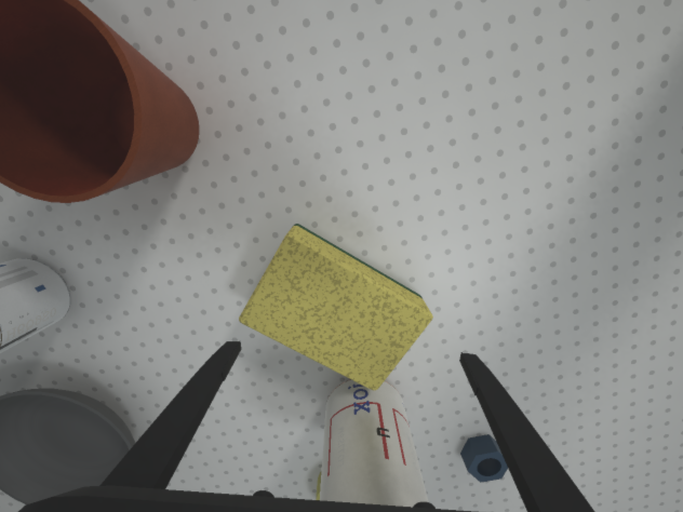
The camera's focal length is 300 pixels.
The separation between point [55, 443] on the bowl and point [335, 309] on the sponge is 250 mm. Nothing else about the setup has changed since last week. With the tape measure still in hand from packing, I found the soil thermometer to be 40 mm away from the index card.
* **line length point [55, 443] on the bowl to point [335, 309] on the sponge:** 250 mm
